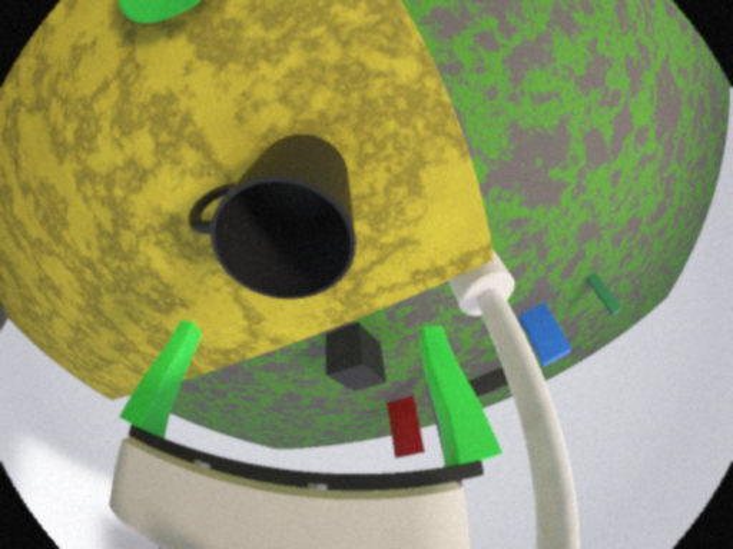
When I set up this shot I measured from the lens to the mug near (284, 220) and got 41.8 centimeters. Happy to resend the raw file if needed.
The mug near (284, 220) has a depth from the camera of 41.8 centimeters.
